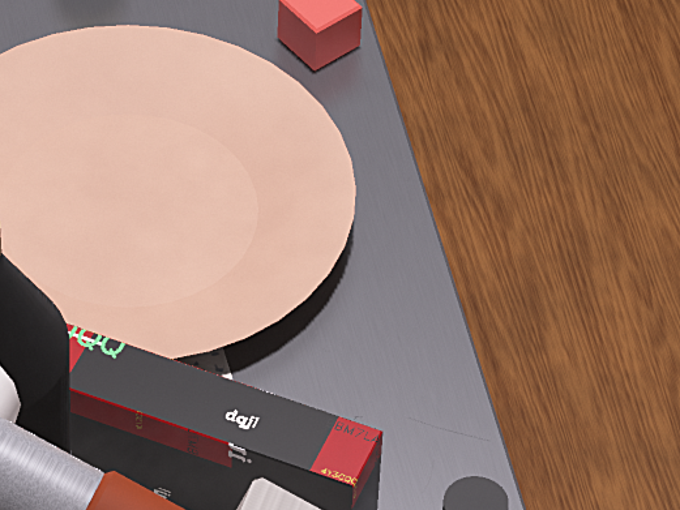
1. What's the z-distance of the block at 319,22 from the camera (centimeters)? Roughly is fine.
241 centimetres.
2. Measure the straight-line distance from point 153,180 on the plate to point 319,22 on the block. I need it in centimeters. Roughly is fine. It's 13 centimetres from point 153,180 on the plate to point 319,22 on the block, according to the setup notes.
13 centimetres.
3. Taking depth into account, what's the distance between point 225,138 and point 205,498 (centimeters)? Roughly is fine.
28 centimetres.
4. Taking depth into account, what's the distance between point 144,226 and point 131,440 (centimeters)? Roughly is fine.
21 centimetres.
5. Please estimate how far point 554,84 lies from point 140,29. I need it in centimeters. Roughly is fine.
102 centimetres.
